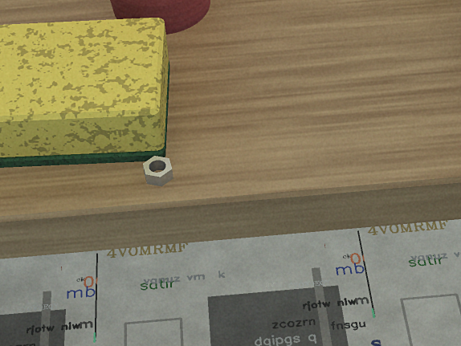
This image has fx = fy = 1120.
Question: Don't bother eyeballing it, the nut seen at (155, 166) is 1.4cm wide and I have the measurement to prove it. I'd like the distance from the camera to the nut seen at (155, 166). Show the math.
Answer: Actual size ~ 1.4 cm, as given
Opposite edges: (144, 174), (171, 167)
Size in the image = sqrt((171 - 144)**2 + (174 - 167)**2) = 28 px
Distance from the camera = focal length * actual size / size in the image = 1120 * 1.4 / 28 = 56.0 cm
